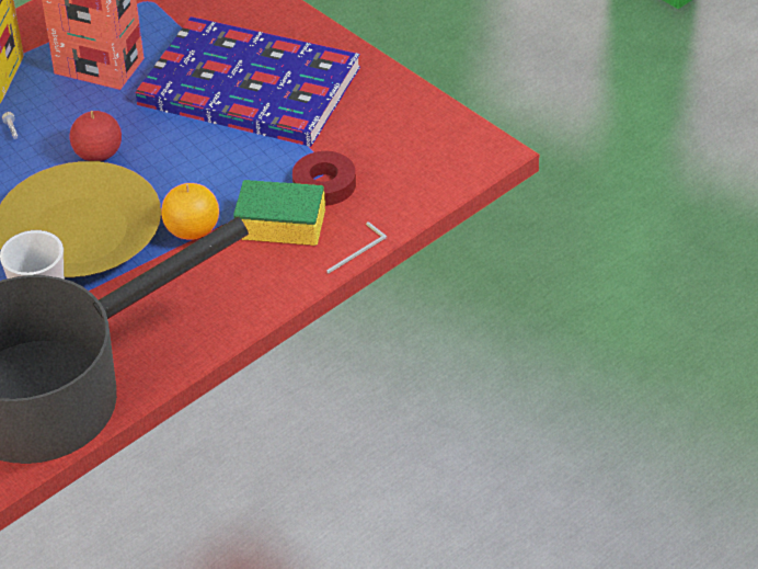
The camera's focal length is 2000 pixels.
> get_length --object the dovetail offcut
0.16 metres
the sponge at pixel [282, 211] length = 0.1 metres.
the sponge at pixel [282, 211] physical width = 0.07 metres.
